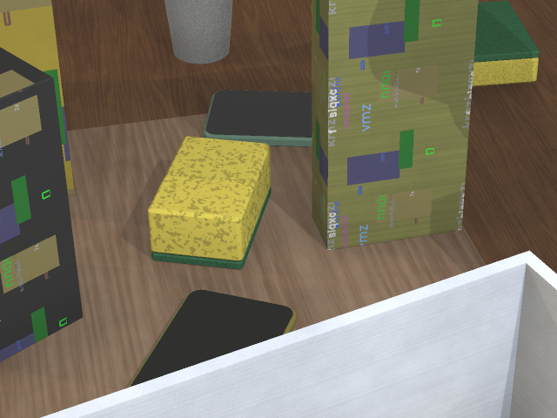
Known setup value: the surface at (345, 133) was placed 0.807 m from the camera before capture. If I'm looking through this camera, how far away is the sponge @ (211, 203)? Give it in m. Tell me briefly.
0.829 m.

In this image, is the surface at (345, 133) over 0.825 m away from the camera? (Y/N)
N

